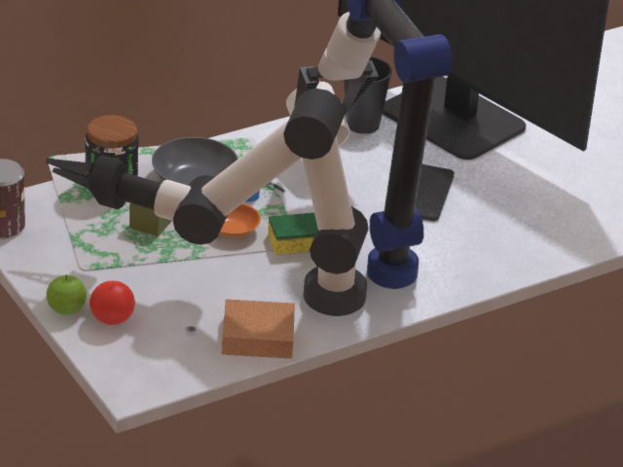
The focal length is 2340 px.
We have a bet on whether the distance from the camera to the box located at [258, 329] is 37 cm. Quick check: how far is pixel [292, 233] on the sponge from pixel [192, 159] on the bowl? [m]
0.29
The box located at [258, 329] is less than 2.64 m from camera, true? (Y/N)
N.
